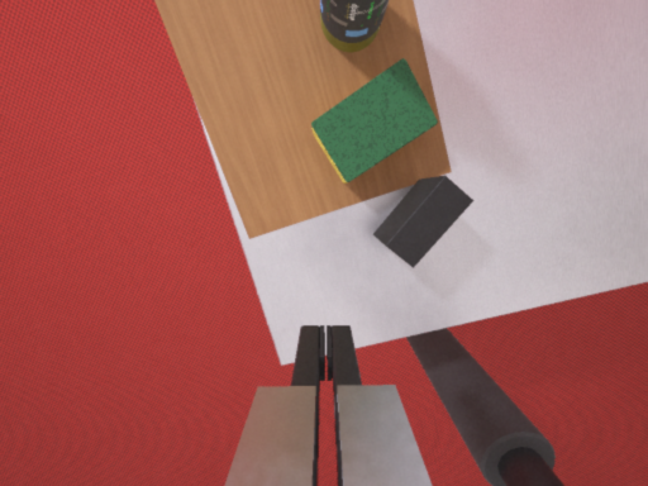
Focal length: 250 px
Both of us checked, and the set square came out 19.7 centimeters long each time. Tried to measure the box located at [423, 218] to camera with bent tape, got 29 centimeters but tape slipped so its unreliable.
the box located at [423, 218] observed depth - 20.7 centimeters
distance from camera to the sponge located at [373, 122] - 21.5 centimeters
